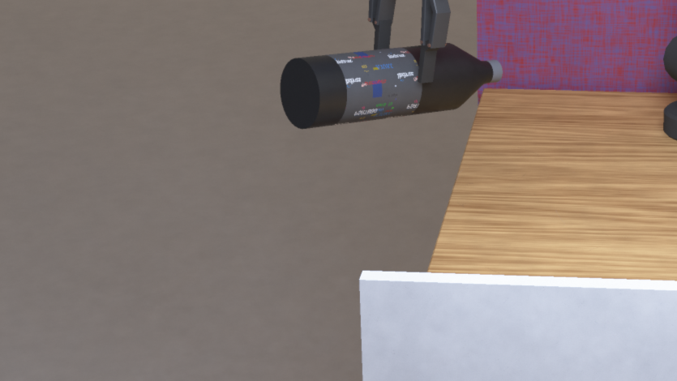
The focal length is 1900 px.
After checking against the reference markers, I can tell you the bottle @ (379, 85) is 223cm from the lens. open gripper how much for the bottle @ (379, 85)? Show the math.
Distance ≈ 223.0 cm (as stated)
Edges: (387, 49), (394, 117)
Size in pixels = sqrt((394 - 387)^2 + (117 - 49)^2) = 68 px
Physical size = distance * size in pixels / focal length = 223.0 * 68 / 1900 = 8.0 cm
